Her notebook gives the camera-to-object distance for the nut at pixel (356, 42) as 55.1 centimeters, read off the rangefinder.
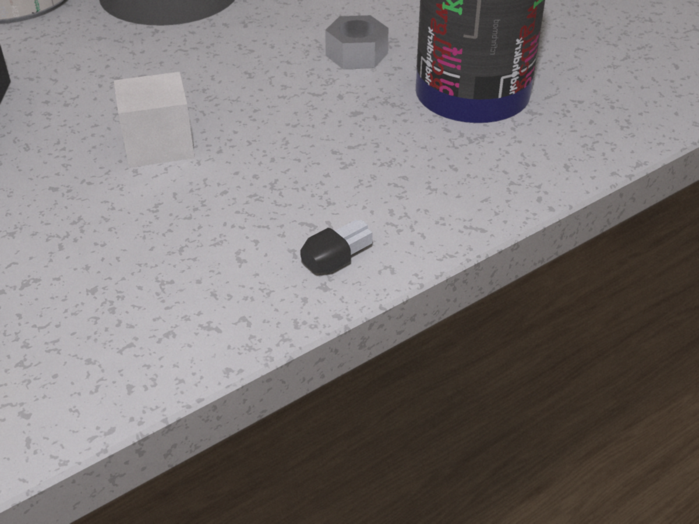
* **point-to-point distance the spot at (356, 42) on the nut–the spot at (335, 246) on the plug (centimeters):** 17.6
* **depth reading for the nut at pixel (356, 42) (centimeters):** 55.1
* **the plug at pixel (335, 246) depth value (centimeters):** 42.4
